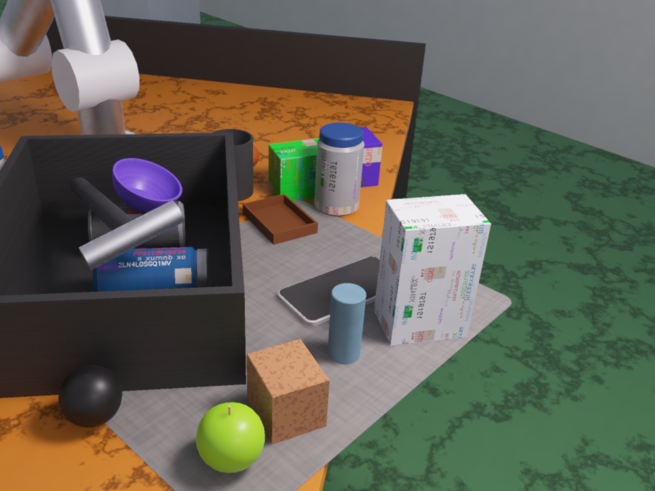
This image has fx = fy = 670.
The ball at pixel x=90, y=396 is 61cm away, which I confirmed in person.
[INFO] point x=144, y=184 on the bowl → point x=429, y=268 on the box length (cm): 40.8
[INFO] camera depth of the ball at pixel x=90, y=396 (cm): 61
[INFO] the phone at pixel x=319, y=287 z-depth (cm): 84.8
